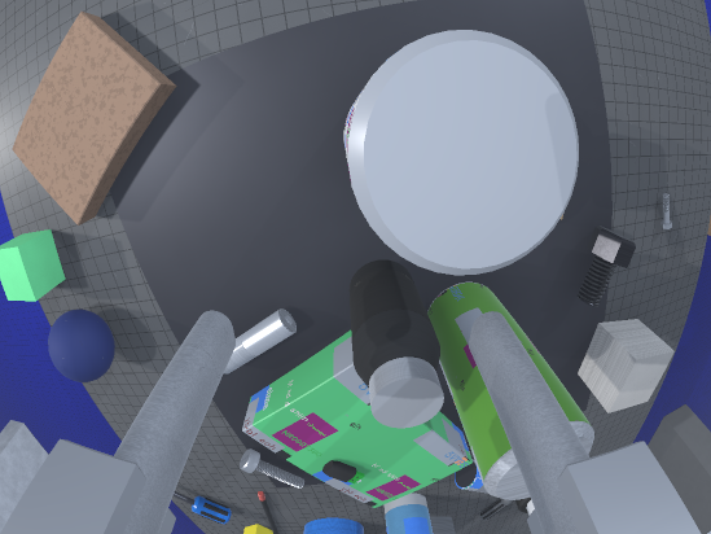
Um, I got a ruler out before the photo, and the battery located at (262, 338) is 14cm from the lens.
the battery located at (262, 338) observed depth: 14cm
